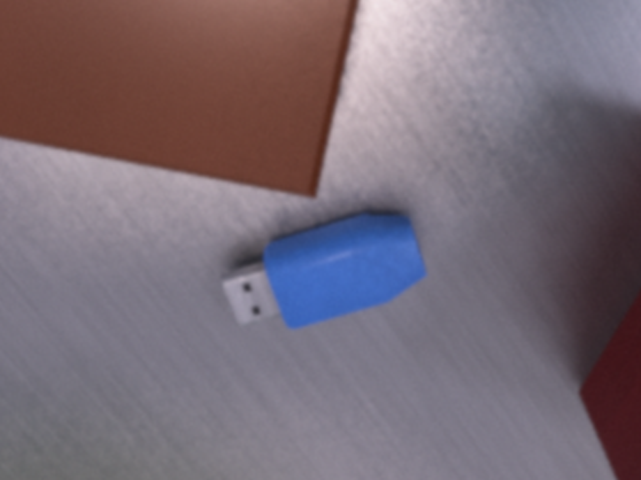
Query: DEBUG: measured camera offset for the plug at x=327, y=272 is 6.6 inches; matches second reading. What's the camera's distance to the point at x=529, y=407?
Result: 7.6 inches
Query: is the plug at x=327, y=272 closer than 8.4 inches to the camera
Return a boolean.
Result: true
